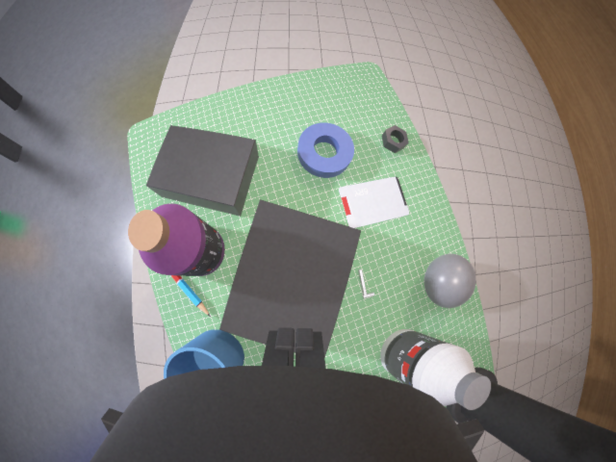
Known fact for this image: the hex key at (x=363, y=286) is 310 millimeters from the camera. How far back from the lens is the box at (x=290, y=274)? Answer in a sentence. The distance from the camera to the box at (x=290, y=274) is 260 millimeters.
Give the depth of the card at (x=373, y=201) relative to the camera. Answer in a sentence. The card at (x=373, y=201) sits 333 millimeters from the camera.
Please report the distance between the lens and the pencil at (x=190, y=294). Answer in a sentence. The scene depth at the pencil at (x=190, y=294) is 285 millimeters.
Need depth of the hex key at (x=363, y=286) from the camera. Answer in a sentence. The scene depth at the hex key at (x=363, y=286) is 310 millimeters.
